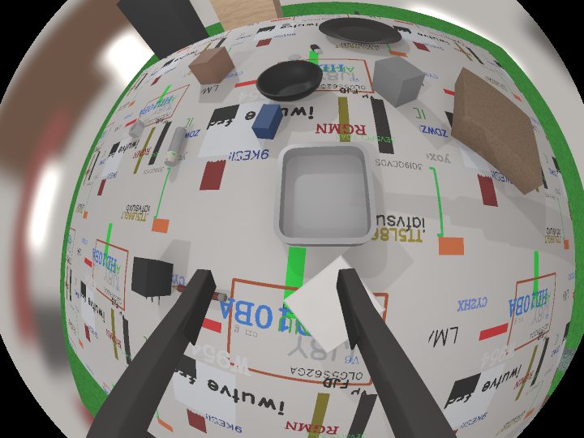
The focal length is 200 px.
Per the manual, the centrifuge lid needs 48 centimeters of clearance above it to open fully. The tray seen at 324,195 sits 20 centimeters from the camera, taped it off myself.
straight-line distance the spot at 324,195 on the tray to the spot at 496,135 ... 25.2 centimeters
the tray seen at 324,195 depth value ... 20 centimeters
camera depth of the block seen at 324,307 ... 12.6 centimeters
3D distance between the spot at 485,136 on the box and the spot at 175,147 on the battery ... 44.1 centimeters
